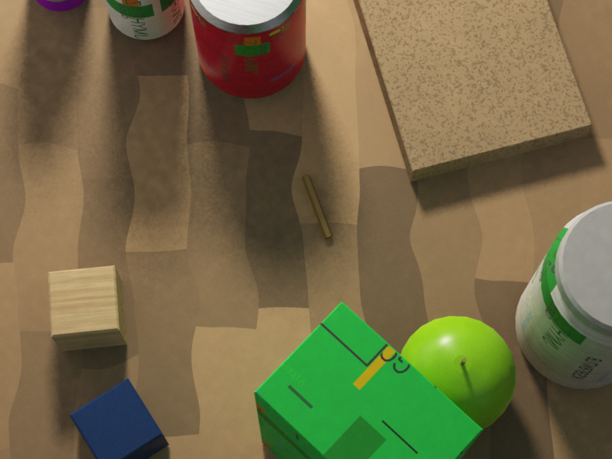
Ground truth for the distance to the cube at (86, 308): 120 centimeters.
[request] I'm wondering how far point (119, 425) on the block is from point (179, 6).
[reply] The segment joining point (119, 425) on the block and point (179, 6) has a length of 40.3 centimeters.
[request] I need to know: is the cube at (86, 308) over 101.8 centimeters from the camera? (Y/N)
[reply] Y.
